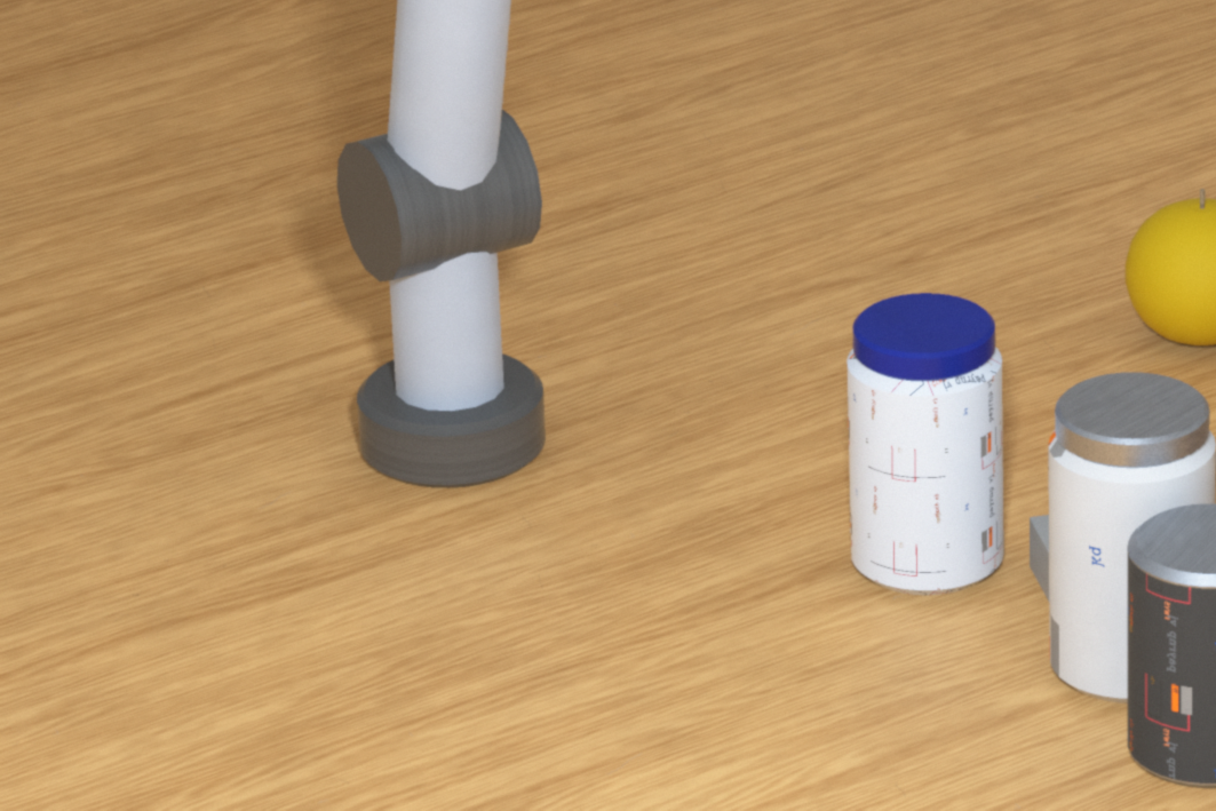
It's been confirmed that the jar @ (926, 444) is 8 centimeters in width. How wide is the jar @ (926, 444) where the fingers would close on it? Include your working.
Actual size ≈ 8.0 cm (from the question)
So the width is 8.0 cm.
